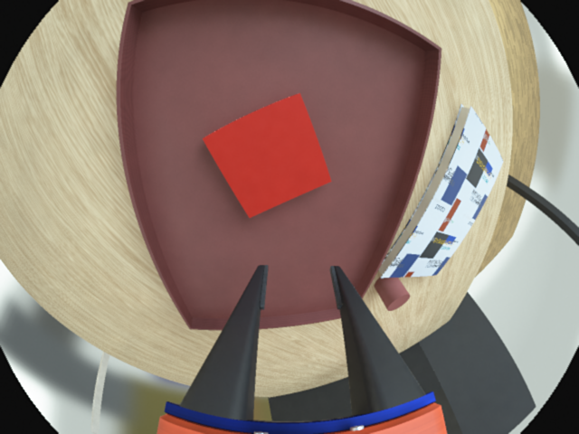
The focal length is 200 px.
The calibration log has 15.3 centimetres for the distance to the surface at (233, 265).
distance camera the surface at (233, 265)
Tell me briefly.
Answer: Along the camera's viewing axis, the surface at (233, 265) is 15.3 centimetres out.
